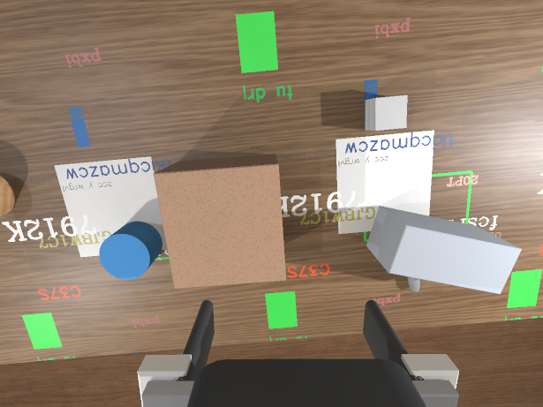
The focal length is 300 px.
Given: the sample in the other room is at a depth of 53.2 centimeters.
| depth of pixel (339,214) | 29.5 centimeters. |
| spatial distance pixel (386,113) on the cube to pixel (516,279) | 24.1 centimeters. |
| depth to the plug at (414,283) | 30.6 centimeters. |
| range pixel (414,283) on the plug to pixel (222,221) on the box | 21.4 centimeters. |
